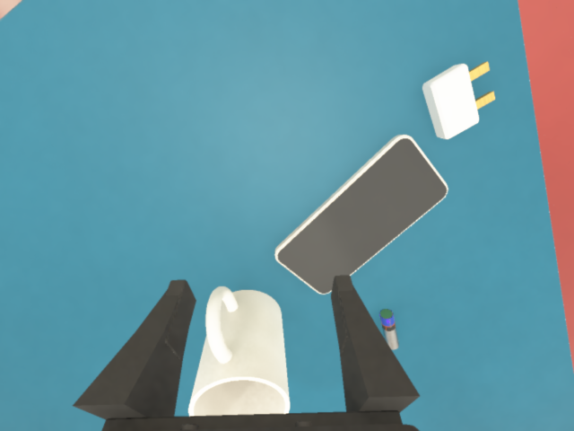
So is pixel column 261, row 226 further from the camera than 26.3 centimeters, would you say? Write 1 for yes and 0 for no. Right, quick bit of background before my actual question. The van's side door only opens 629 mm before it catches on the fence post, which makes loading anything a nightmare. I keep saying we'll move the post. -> 0
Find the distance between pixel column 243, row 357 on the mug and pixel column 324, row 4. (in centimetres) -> 25
